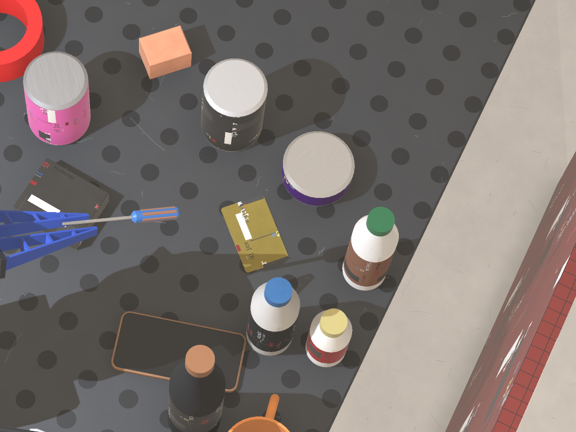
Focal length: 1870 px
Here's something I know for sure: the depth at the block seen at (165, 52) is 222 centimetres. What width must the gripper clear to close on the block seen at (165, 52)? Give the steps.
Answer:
Distance = 222.0 cm (given)
Edge pixels: (142, 59), (188, 44)
Size in pixels = √((188 − 142)² + (59 − 44)²) = 48 px
Physical size = distance × size in pixels / focal length = 222.0 × 48 / 1870 = 5.7 cm
